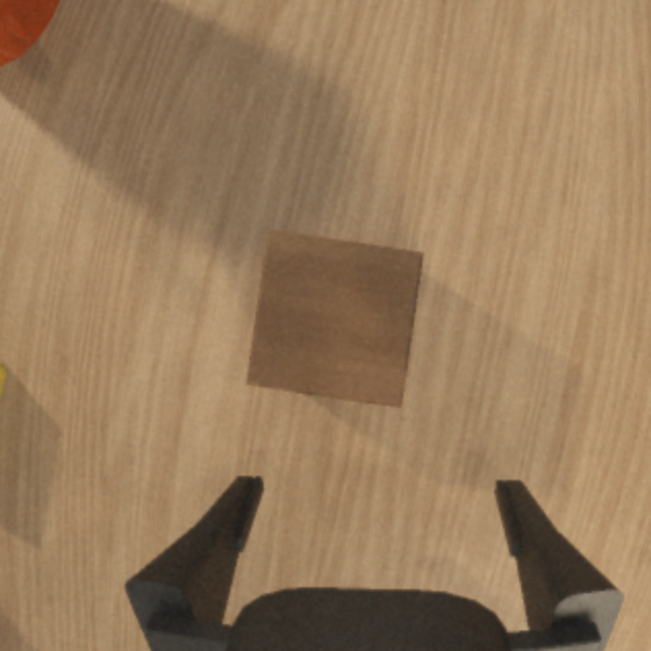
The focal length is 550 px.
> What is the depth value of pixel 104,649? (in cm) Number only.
22.4
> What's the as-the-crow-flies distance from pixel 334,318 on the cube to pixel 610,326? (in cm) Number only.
12.2
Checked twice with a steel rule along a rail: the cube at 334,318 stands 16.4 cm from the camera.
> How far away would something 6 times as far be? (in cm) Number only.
98.4
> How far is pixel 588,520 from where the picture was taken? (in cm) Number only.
21
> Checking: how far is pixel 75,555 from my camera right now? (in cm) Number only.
22.2
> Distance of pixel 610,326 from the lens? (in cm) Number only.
20.6
